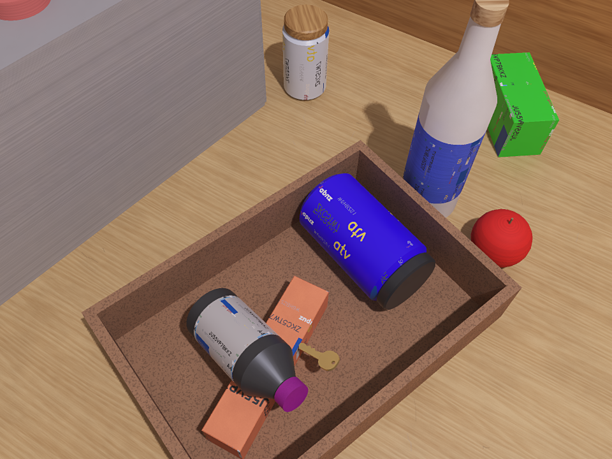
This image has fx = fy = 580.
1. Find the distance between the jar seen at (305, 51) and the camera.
778 mm.
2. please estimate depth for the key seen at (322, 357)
589 mm.
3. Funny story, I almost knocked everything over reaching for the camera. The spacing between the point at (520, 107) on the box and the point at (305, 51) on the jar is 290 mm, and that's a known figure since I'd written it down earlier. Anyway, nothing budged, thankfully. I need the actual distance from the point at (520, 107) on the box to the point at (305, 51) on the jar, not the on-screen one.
290 mm.
